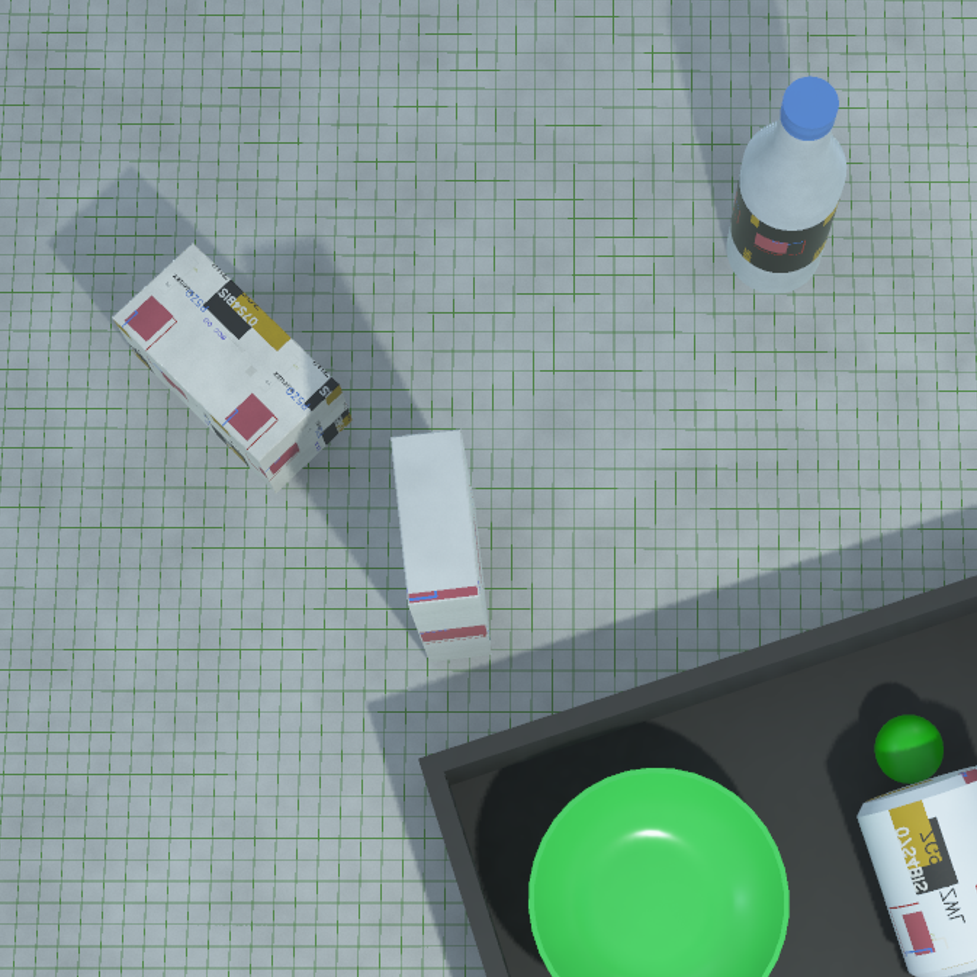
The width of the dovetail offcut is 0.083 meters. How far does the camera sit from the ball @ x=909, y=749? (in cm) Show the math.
True span ~ 3.8 cm
Edge pixels: (879, 764), (938, 734)
Span in pixels = sqrt((938 - 879)**2 + (764 - 734)**2) = 66 px
Focal length ~ 2290 px
Distance = focal length * true span / span in pixels = 2290 * 3.8 / 66 = 131.8 cm
